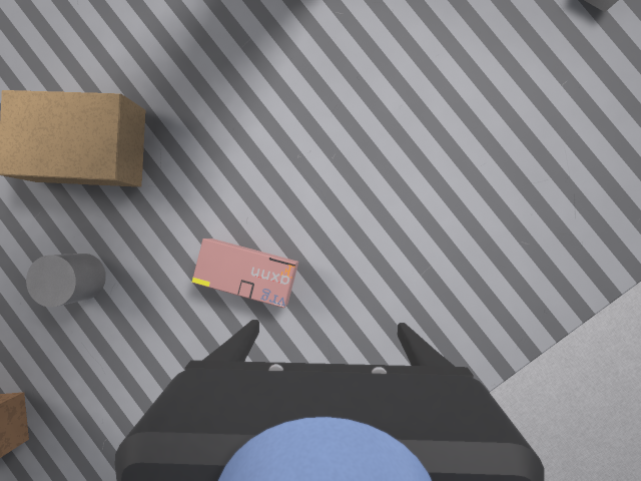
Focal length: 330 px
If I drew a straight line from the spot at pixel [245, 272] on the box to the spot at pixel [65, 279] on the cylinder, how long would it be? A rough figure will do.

roughly 14 cm

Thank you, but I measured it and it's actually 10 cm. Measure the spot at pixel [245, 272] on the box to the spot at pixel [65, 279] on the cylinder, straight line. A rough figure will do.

10 cm

